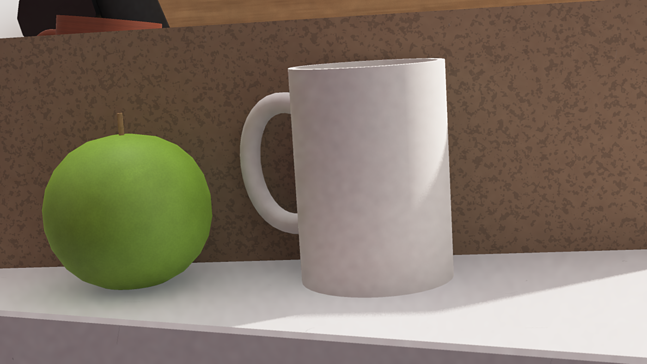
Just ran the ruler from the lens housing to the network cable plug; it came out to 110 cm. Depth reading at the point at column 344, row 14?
Roughly 115.3 cm.
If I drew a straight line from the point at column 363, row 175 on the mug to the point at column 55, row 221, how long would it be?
Roughly 13.8 cm.
